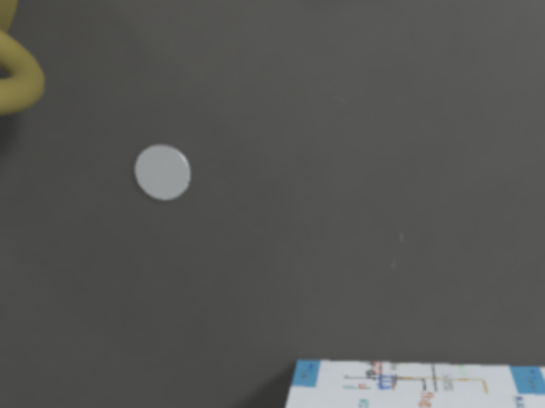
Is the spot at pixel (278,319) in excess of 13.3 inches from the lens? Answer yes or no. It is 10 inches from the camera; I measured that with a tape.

No.

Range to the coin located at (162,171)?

Approximately 9.5 inches.

